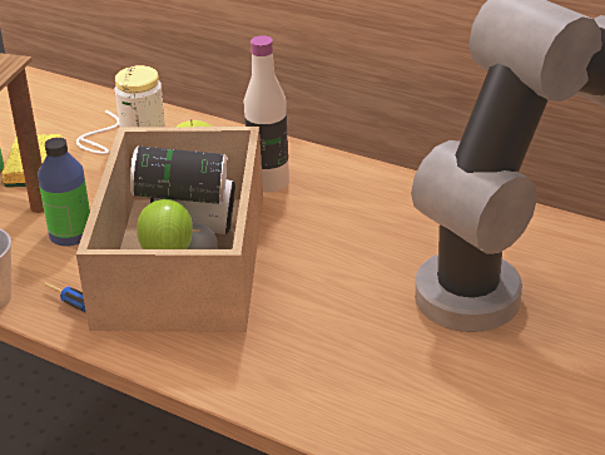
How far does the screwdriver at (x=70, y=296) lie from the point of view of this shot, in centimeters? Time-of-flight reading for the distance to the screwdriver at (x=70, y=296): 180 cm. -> 180 cm.
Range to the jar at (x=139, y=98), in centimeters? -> 211 cm.
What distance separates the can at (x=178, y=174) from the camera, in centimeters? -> 181 cm.
